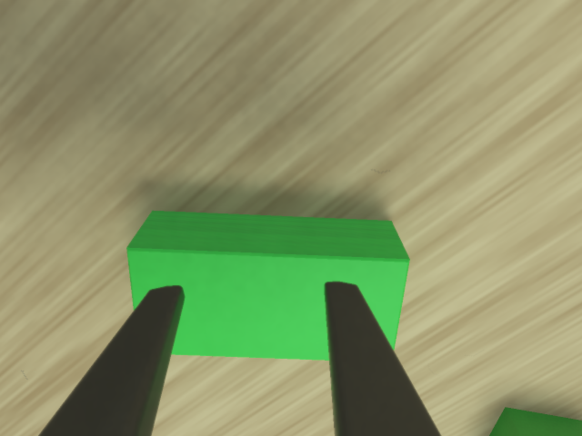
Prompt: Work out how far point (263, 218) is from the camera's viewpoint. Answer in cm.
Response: 13.2

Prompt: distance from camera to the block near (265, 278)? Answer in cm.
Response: 11.5

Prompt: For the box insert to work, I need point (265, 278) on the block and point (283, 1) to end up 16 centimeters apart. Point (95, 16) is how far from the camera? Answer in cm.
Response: 11.3

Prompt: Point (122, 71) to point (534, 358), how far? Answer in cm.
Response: 15.6

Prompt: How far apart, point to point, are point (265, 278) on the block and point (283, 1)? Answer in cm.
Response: 6.8

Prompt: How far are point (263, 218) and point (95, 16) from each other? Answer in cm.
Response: 6.6

